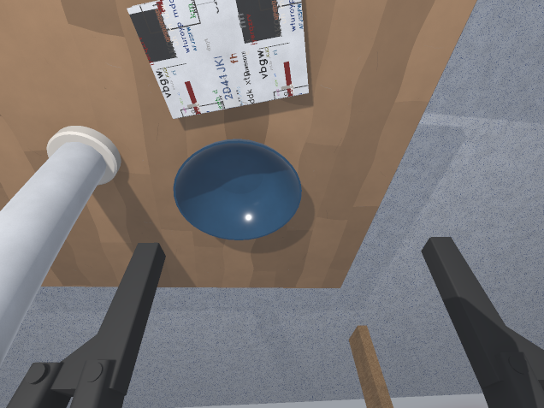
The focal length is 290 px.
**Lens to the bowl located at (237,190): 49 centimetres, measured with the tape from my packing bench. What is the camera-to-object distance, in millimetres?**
From what you told me, 490mm.

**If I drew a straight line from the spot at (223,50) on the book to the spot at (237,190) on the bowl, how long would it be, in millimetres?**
It comes to 219mm.

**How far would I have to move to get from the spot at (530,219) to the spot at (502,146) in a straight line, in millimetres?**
I get 729mm.

